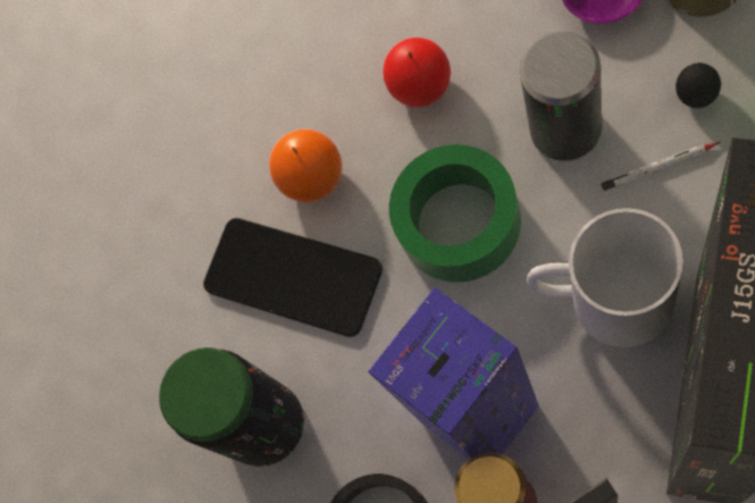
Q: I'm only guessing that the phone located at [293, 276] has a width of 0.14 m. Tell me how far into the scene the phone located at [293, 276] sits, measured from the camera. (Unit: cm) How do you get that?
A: True span ≈ 7.7 cm
Endpoints: (280, 316), (304, 238)
Apparent span = √((304 - 280)² + (316 - 238)²) = 82 px
Focal length ≈ 1070 px
Distance from the camera = focal length × true span / apparent span = 1070 × 7.7 / 82 = 100.5 cm
